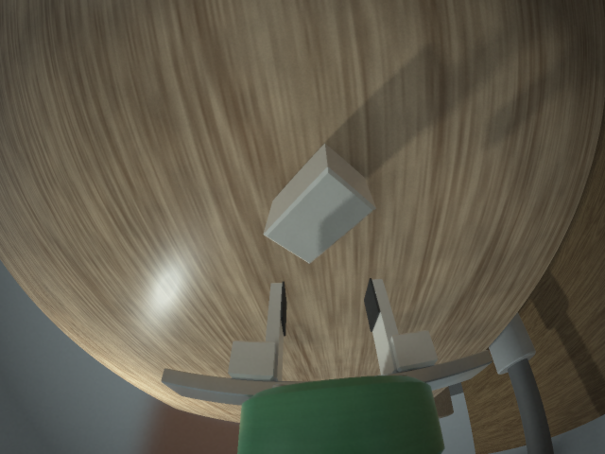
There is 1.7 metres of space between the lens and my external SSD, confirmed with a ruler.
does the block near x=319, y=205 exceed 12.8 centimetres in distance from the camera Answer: No.
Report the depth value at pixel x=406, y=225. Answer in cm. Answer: 13.6
